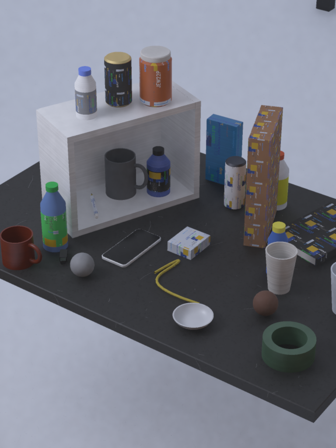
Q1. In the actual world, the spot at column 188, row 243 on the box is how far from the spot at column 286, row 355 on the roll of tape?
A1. 49 cm

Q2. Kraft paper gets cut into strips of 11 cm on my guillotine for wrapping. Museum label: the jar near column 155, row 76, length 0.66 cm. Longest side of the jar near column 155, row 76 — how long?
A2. Roughly 15 cm. The 0.66 cm figure must have the wrong number or unit.

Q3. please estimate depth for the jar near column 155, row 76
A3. 268 cm

